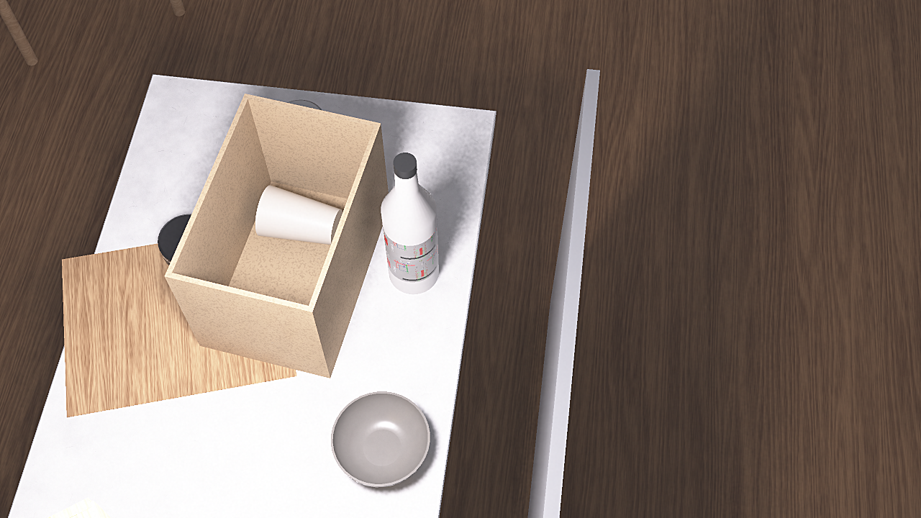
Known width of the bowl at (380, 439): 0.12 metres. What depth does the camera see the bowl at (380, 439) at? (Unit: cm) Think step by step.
True size = 12.0 cm (from the question)
Opposite edges: (345, 473), (414, 404)
Apparent size = √((414 − 345)² + (473 − 404)²) = 98 px
Focal length ≈ 1120 px
Distance = focal length × true size ÷ apparent size = 1120 × 12.0 ÷ 98 = 137.1 cm
